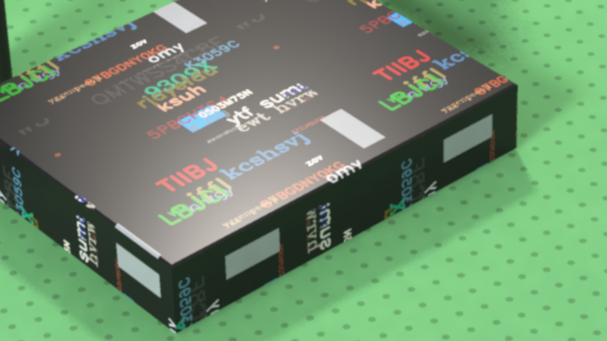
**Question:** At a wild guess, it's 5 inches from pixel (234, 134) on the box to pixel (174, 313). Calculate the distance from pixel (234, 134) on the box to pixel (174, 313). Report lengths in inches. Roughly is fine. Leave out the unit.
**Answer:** 3

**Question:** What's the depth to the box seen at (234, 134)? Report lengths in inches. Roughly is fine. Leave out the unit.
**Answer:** 37

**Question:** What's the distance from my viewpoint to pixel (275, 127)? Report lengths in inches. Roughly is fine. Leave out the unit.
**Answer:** 37

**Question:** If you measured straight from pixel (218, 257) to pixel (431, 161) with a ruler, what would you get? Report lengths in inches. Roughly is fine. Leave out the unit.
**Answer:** 4

